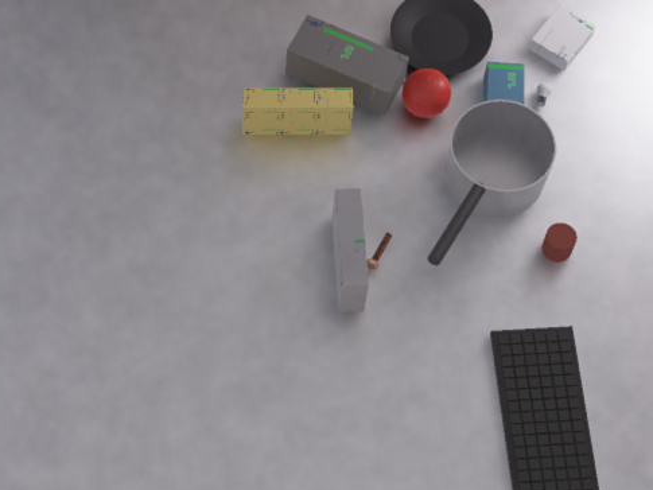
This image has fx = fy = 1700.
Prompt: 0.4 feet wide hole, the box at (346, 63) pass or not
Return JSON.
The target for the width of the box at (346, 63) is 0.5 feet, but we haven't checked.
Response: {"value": true}

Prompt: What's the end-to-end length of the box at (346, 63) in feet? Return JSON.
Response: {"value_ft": 0.6}

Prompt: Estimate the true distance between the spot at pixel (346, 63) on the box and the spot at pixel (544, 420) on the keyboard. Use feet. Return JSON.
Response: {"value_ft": 2.2}

